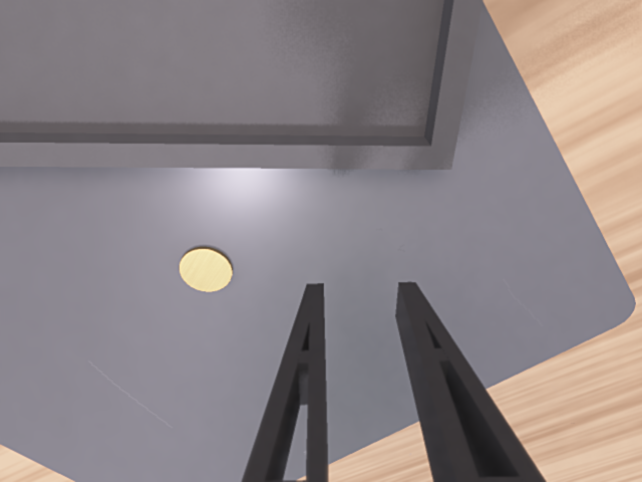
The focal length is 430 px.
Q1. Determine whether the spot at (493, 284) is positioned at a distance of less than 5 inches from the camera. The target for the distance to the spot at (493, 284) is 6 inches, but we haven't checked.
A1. No

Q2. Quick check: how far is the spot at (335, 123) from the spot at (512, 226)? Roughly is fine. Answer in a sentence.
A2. The vector from the spot at (335, 123) to the spot at (512, 226) has a length of 3 inches.

